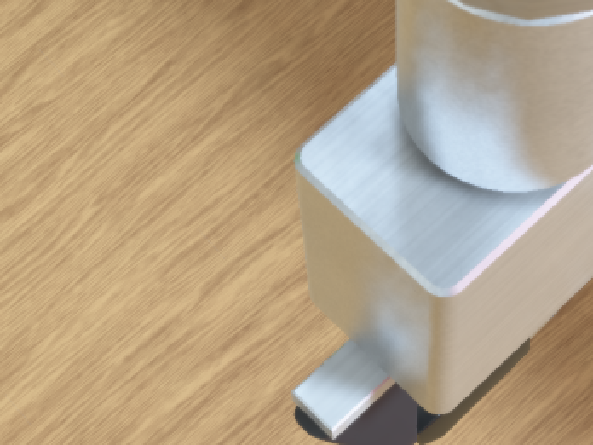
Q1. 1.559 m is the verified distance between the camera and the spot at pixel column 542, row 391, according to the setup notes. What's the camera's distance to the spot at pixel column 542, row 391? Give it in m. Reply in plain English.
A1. Seen from the camera, the spot at pixel column 542, row 391 lies at a depth of 1.559 m.

